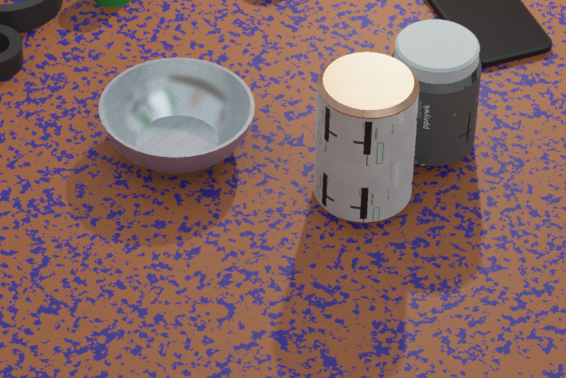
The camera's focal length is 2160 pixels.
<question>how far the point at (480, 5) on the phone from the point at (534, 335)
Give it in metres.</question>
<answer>~0.37 m</answer>
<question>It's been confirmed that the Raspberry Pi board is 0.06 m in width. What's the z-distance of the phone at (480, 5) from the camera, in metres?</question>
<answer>The phone at (480, 5) sits about 1.8 m away.</answer>
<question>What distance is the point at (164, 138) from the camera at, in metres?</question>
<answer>It's 1.68 m away.</answer>
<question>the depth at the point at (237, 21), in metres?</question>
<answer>Its depth is about 1.79 m.</answer>
